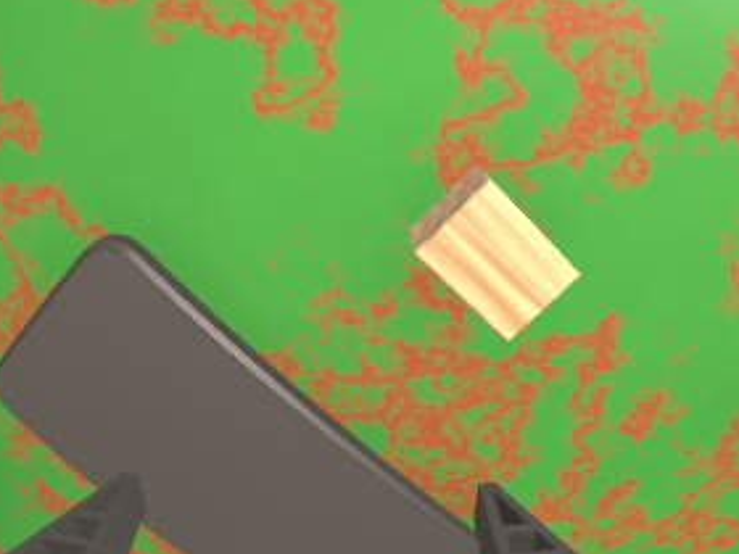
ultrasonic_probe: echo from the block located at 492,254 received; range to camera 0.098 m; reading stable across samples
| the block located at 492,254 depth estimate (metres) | 0.098 |
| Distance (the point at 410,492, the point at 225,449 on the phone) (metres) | 0.04 |
